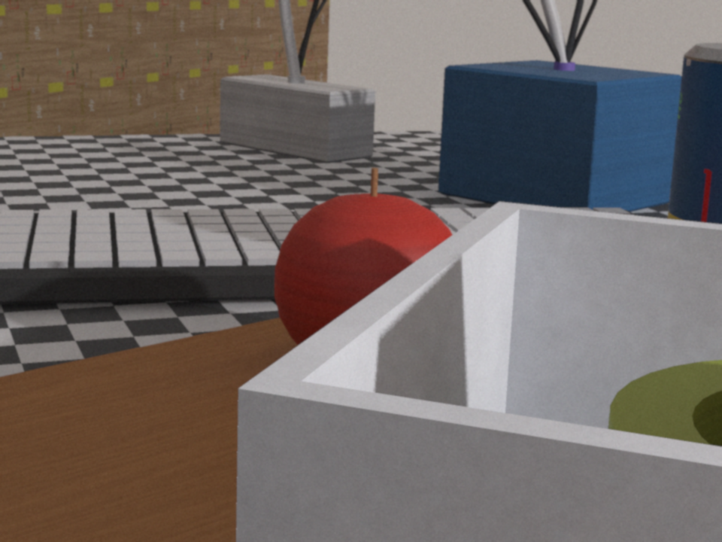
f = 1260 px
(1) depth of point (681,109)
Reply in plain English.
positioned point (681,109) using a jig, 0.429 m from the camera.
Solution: It's 0.429 m away.
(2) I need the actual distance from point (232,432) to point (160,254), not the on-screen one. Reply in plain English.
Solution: I get 0.162 m.
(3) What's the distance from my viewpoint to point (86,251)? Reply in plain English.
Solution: The depth is 0.497 m.
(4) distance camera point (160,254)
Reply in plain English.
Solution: It's 0.504 m away.
